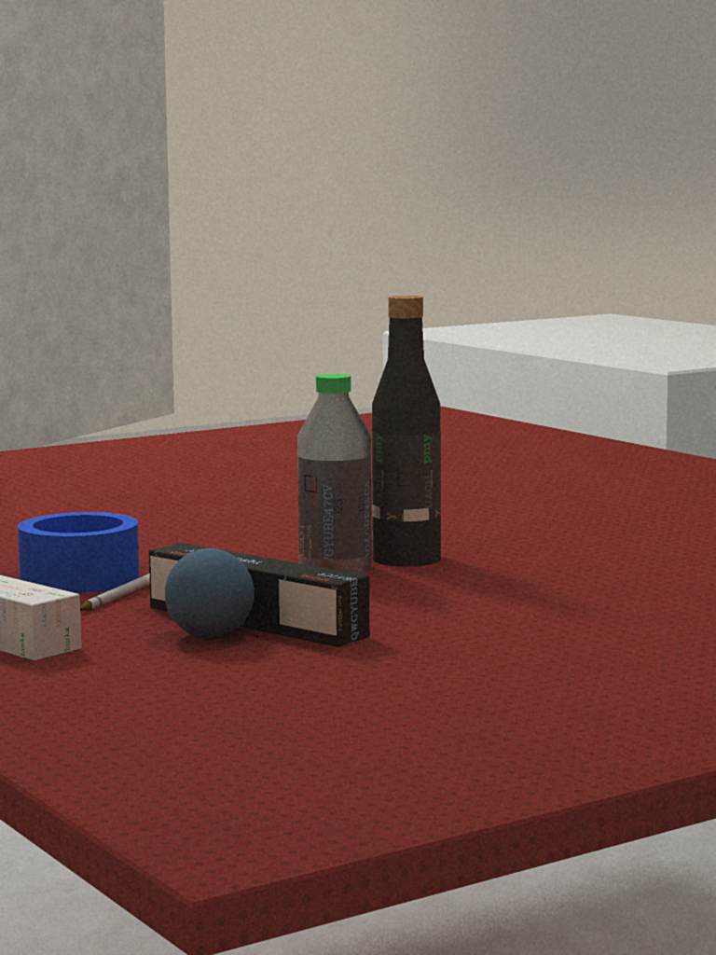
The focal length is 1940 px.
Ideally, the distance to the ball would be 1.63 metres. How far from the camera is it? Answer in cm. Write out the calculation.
Physical span ≈ 6.5 cm
Edge pixels: (165, 593), (253, 593)
Span in pixels = 253 - 165 = 88 px
Distance from the camera = focal length * physical span / span in pixels = 1940 * 6.5 / 88 = 143.3 cm
